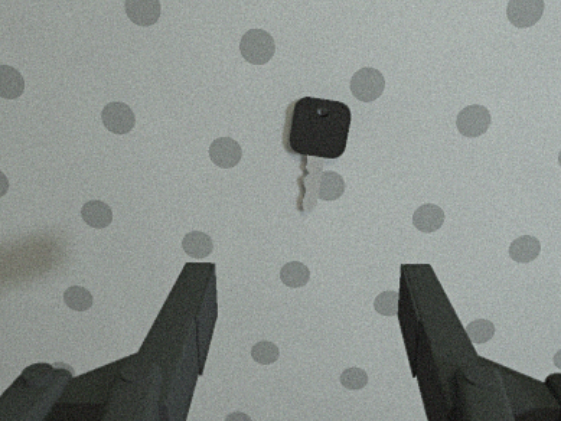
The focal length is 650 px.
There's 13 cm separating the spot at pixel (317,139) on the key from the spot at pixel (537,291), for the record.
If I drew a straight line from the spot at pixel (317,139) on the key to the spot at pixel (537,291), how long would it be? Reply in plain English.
Going straight from the spot at pixel (317,139) on the key to the spot at pixel (537,291) covers 13 cm.
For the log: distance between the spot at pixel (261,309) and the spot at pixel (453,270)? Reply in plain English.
The 3D distance between the spot at pixel (261,309) and the spot at pixel (453,270) comes to 9.4 cm.
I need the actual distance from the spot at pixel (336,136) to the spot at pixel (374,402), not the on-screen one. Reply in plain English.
From the spot at pixel (336,136) to the spot at pixel (374,402) it is 14.8 cm.
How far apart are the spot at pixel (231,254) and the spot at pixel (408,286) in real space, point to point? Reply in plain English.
Going straight from the spot at pixel (231,254) to the spot at pixel (408,286) covers 17.3 cm.
